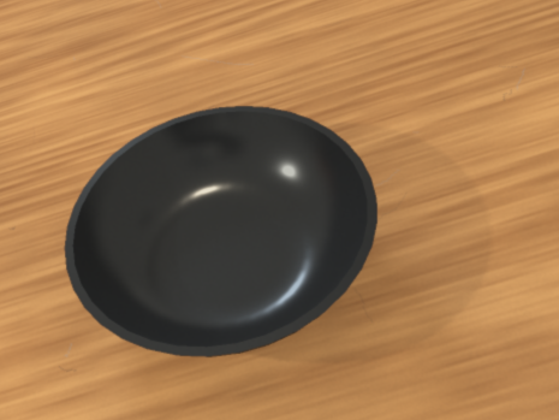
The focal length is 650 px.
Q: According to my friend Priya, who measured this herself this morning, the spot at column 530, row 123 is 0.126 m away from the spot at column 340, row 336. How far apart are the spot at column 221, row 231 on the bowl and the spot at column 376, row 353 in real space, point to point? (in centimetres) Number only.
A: 7.8
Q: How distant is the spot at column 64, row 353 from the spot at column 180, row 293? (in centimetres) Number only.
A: 5
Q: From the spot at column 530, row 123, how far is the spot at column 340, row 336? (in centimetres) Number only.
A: 12.6
